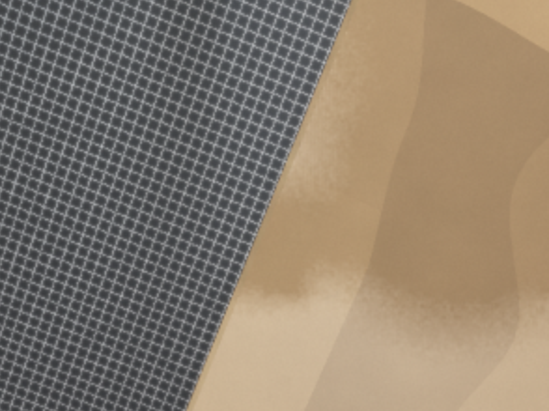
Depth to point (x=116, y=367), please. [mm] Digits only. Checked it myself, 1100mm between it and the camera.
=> 1100
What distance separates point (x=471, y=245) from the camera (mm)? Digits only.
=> 153
